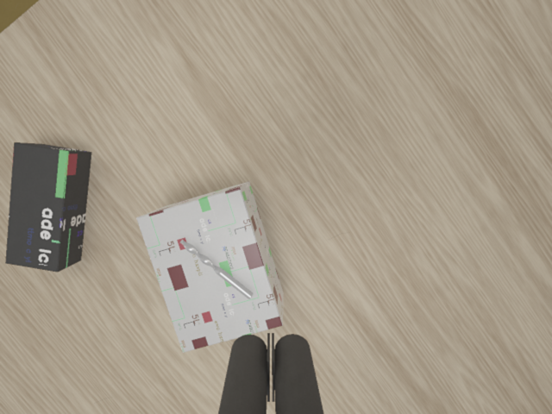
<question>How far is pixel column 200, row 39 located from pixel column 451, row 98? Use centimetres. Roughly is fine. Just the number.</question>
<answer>24</answer>
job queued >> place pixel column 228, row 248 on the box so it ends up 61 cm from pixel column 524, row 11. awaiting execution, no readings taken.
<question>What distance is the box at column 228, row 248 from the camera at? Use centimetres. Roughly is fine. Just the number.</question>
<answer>29</answer>
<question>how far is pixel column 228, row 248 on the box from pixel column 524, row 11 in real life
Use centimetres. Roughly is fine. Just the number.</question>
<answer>33</answer>
